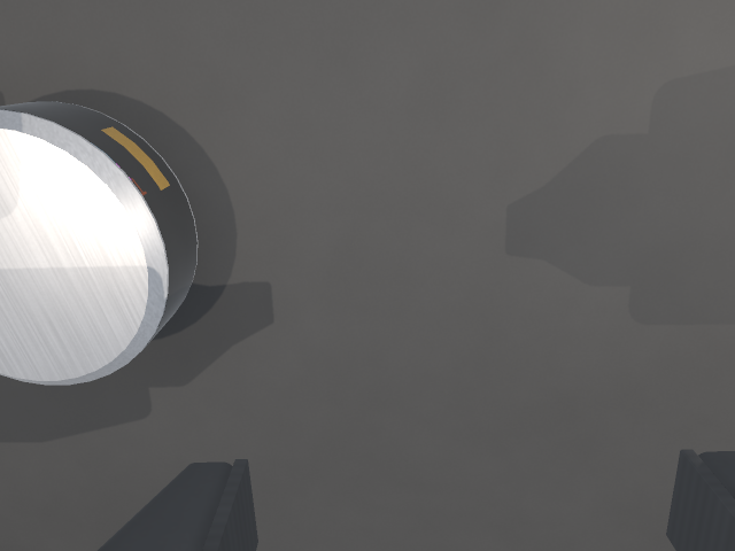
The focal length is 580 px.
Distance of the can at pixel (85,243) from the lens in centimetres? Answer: 16.2 cm.
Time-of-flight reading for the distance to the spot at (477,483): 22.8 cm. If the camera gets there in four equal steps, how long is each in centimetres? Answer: 5.7 cm.
